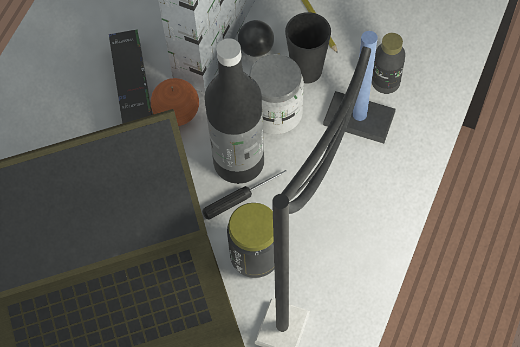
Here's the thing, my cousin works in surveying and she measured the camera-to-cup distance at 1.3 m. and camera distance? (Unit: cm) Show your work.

Distance ≈ 130.0 cm (as stated)
Answer: 130.0 cm
